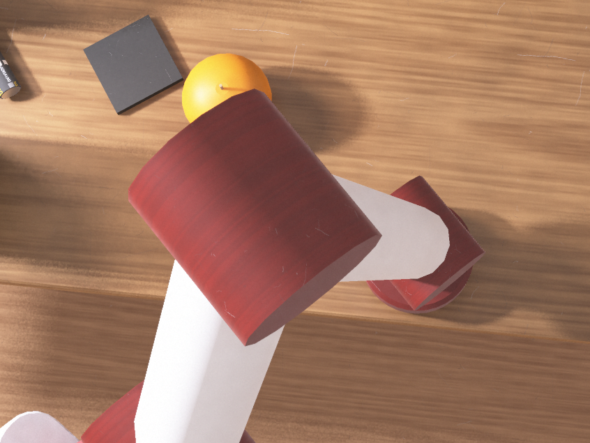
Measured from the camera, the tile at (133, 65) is 1.28 metres away.
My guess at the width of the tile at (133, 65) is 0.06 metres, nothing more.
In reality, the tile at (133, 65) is 0.07 metres wide.
